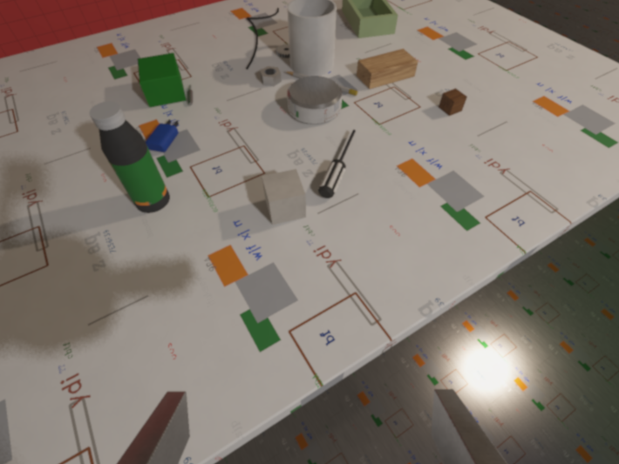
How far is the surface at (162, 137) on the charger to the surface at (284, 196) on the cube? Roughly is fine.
23 cm

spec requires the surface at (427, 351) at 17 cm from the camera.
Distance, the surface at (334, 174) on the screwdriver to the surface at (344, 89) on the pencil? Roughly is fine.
22 cm

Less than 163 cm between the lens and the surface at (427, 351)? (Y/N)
Y

